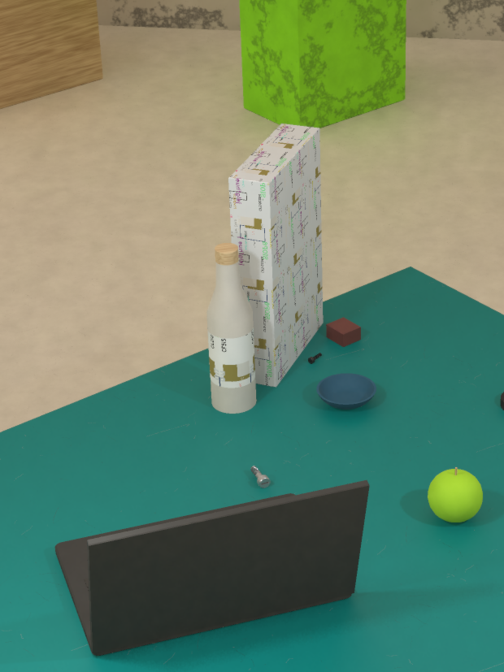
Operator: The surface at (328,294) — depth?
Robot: Approximately 3.93m.
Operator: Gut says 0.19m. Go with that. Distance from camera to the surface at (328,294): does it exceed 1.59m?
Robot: Yes.
